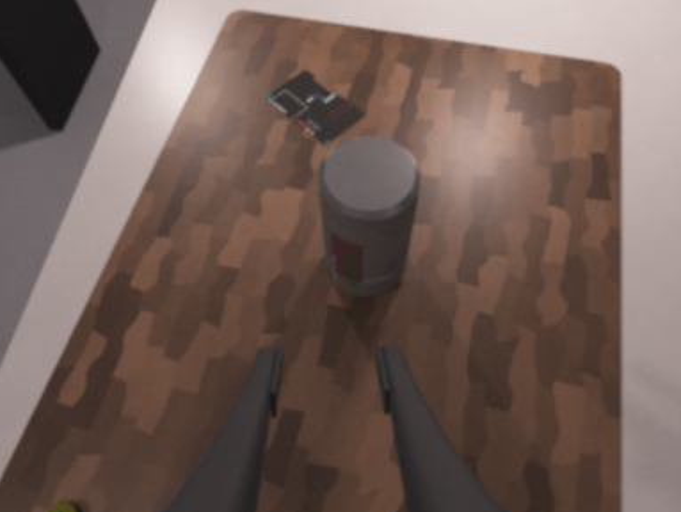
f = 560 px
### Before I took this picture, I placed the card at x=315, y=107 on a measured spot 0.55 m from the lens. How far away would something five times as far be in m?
2.75 m

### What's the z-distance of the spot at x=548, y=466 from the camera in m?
0.39 m

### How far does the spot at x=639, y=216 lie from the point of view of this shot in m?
0.486 m

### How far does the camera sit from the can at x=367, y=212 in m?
0.347 m

